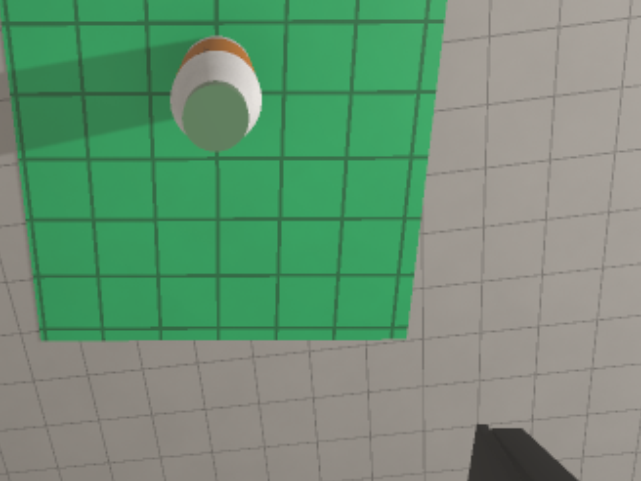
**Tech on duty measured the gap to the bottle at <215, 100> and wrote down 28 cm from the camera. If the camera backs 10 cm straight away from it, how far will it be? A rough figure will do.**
38 cm

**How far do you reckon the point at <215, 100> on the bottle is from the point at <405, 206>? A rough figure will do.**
22 cm

